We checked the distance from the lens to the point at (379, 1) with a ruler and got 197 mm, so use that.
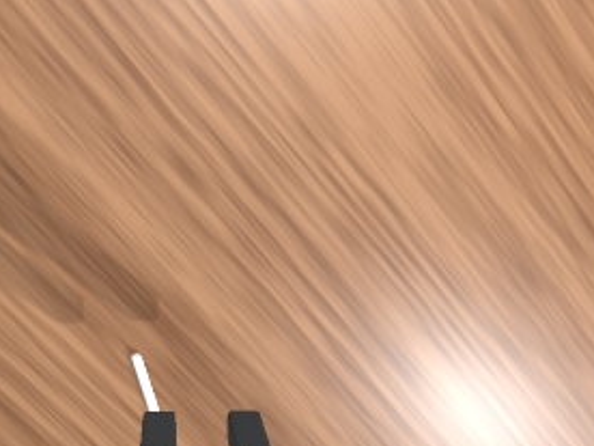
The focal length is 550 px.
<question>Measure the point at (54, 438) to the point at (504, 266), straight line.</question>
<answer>186 mm</answer>
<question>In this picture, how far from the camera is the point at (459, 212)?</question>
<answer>221 mm</answer>
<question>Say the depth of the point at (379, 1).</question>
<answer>197 mm</answer>
